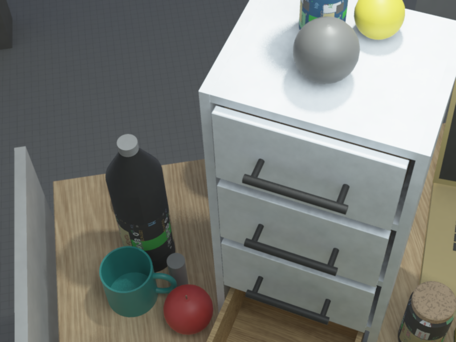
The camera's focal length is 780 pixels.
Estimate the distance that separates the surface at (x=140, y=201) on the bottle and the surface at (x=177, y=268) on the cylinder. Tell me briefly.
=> Just about 6 inches.
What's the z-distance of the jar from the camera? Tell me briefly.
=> I'd say 45.1 inches.
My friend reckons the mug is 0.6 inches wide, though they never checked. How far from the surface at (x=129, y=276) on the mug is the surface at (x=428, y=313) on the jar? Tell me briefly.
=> About 20 inches.
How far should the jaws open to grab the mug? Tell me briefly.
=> Something like 4.6 inches.
